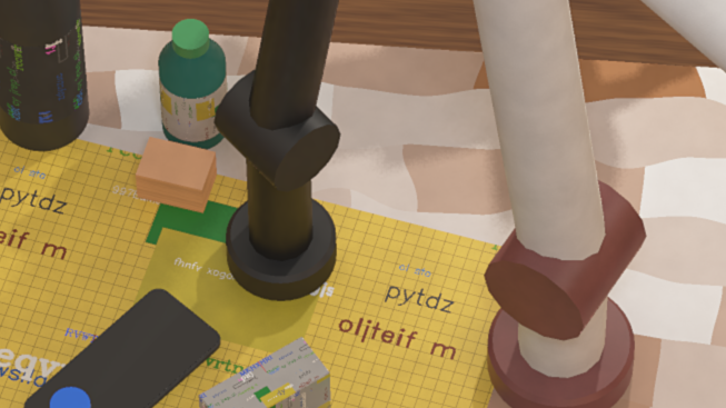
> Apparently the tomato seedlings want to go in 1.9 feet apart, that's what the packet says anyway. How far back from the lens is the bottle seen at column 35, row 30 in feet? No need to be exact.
The bottle seen at column 35, row 30 sits 14 feet from the camera.
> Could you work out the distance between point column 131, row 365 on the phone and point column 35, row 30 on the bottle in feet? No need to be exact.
From point column 131, row 365 on the phone to point column 35, row 30 on the bottle it is 1 foot.
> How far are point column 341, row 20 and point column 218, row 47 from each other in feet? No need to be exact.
Straight-line distance, point column 341, row 20 to point column 218, row 47: 3 feet.
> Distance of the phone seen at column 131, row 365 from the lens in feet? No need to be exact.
The distance from the camera to the phone seen at column 131, row 365 is 14 feet.
